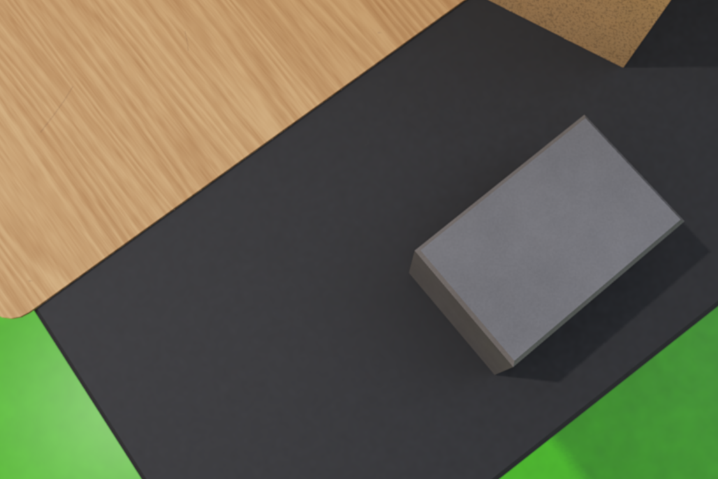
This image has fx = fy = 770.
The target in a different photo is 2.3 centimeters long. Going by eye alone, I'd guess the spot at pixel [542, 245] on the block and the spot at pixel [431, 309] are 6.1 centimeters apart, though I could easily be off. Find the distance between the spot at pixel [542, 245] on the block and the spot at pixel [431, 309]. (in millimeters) 56 millimetres
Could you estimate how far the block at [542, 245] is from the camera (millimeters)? 261 millimetres
